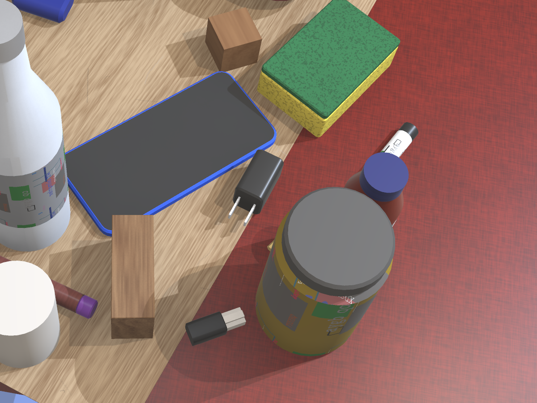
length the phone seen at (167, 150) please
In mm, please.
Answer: approximately 160 millimeters
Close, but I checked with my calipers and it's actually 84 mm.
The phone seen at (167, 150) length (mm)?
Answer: 84 millimeters
